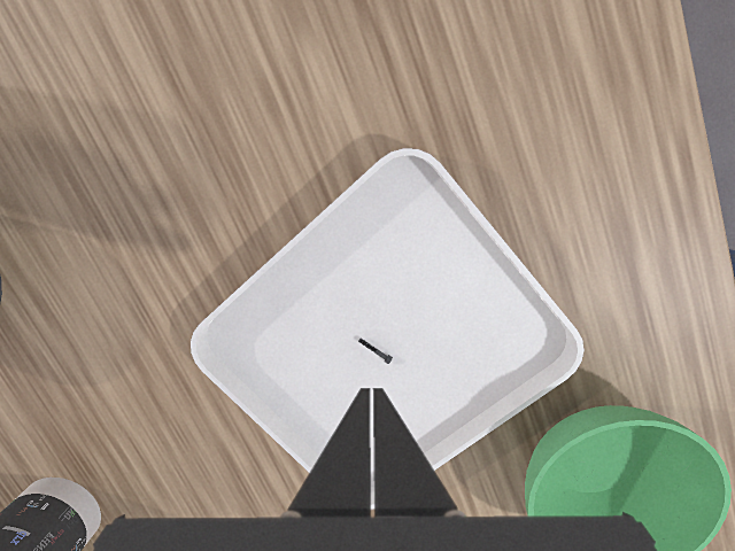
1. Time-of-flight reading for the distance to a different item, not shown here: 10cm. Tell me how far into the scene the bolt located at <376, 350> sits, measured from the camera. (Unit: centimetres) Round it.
25
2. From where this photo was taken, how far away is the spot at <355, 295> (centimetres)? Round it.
25
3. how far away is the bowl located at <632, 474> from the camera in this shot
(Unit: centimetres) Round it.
27
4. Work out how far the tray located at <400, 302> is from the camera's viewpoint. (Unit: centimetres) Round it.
25
